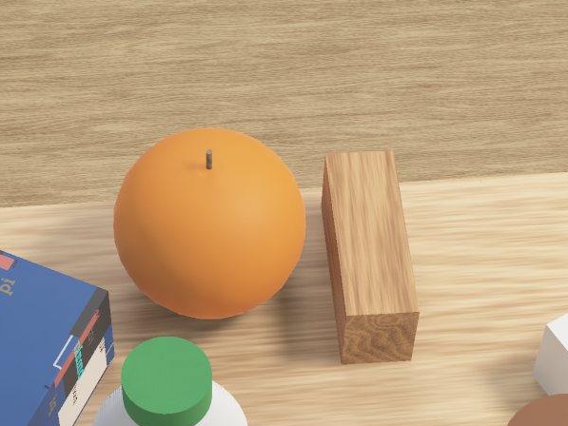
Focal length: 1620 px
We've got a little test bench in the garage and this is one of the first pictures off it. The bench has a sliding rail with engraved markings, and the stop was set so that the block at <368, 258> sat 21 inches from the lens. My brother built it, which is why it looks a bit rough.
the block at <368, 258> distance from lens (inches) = 21
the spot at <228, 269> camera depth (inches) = 20.2
